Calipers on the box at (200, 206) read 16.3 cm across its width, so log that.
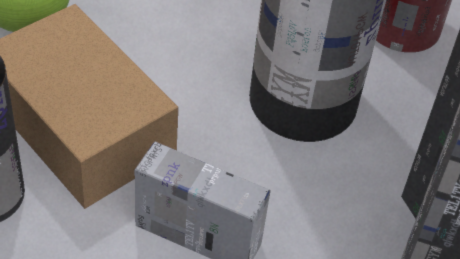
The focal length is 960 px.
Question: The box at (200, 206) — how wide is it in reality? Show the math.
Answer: Actual size = 16.3 cm, as given
So the width is 16.3 cm.
